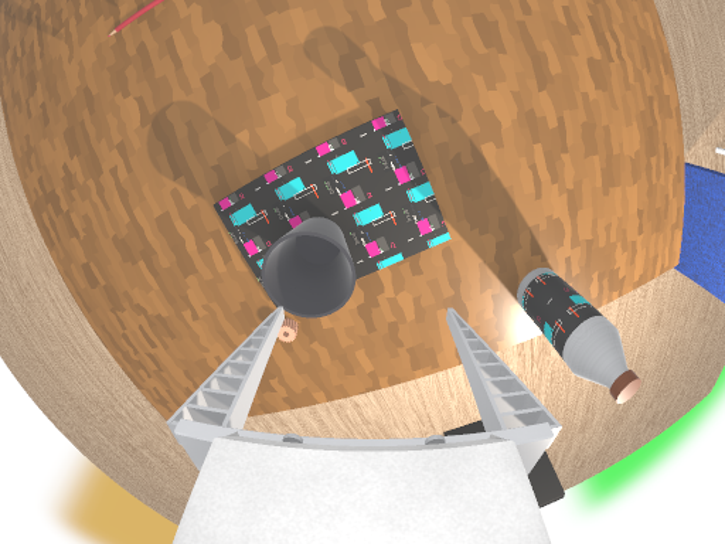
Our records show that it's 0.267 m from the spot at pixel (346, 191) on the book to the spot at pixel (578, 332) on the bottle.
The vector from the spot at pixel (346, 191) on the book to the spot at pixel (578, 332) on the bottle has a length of 0.267 m.
